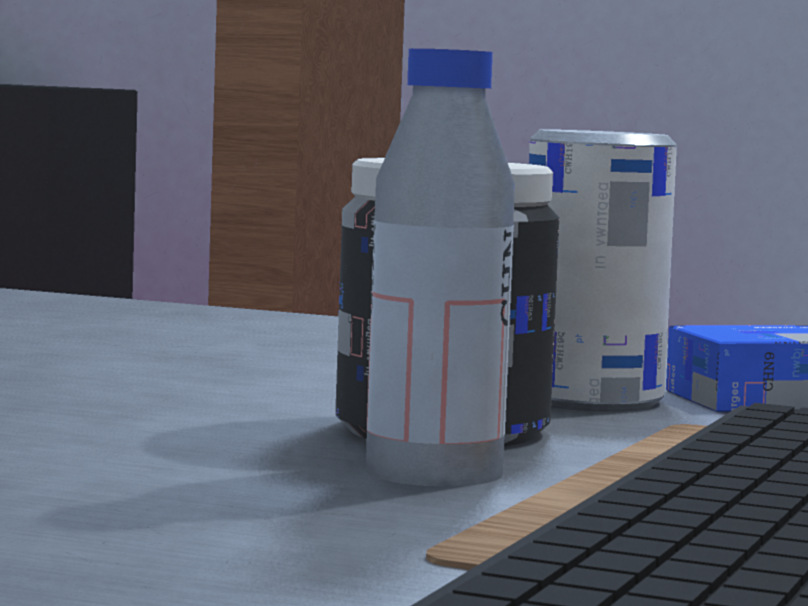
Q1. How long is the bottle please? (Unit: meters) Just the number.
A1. 0.152

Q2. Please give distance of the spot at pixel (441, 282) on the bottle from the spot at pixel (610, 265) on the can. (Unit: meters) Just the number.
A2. 0.18

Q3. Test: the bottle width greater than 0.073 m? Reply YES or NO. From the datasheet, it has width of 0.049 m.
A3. NO.

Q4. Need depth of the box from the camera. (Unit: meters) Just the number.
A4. 0.85

